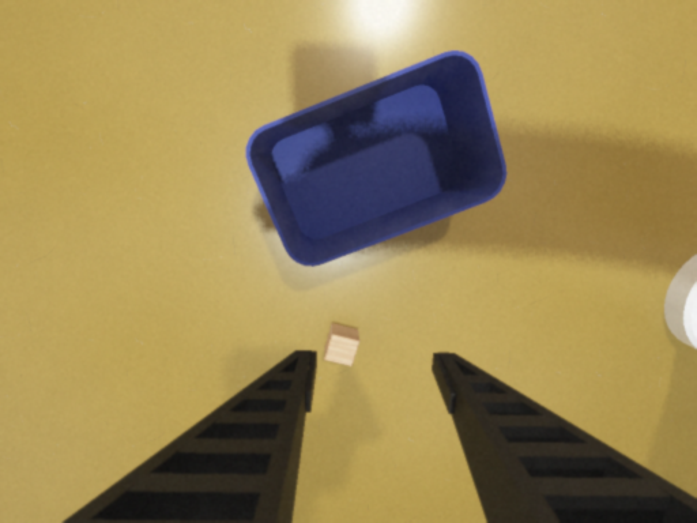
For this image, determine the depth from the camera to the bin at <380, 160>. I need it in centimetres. approx. 25.5 centimetres
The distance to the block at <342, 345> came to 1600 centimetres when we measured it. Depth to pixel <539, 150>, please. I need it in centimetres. approx. 26.1 centimetres
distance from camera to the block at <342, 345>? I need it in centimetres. That 1600 centimetres doesn't fit this picture. I'd estimate 26.9 centimetres.
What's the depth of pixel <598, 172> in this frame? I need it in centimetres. approx. 26.6 centimetres
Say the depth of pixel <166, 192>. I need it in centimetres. approx. 25.7 centimetres
